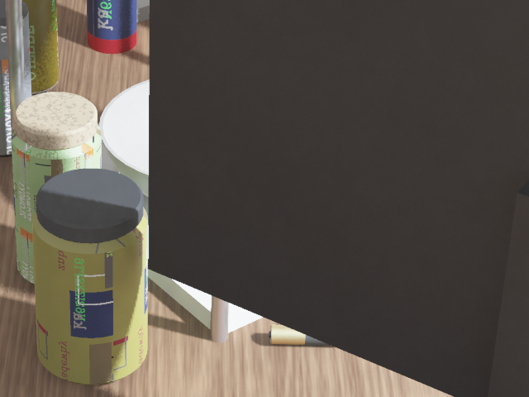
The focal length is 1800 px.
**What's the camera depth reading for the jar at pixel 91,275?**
I'd say 1.23 m.

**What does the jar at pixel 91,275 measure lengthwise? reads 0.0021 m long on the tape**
About 0.15 m, going by the photo. Is 0.0021 m a typo?

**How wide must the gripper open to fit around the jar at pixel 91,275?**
My estimate is 0.08 m.

